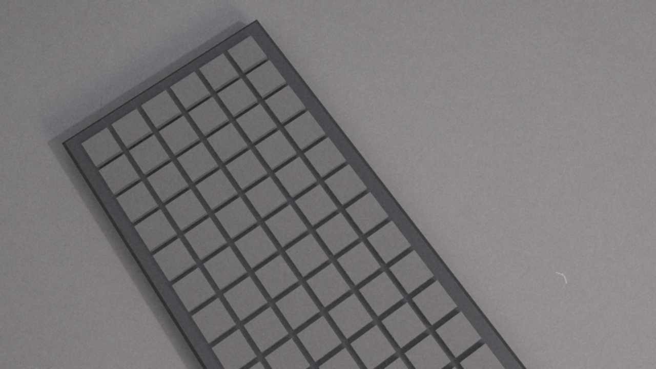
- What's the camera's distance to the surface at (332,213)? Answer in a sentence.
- Measured from the camera, the surface at (332,213) is 0.355 m away.
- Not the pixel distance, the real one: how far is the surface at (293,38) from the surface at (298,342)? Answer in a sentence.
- The direct distance between the surface at (293,38) and the surface at (298,342) works out to 0.177 m.
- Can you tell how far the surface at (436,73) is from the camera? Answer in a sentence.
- The range from the camera to the surface at (436,73) is 0.392 m.
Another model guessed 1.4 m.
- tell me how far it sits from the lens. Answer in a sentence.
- The scene depth at the surface at (436,73) is 0.392 m.
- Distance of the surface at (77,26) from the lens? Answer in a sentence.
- In camera coordinates, the surface at (77,26) has a depth of 0.409 m.
